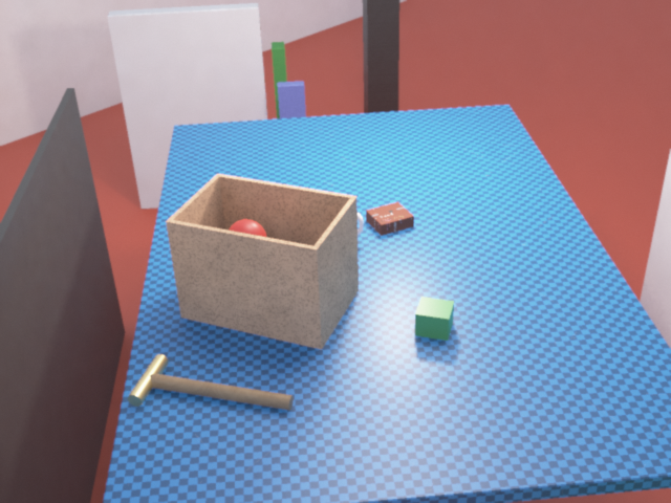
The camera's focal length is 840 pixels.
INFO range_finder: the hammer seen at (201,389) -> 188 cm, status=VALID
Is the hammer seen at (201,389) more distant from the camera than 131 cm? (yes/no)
yes
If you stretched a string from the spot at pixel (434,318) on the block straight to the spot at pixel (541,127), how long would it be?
~362 cm
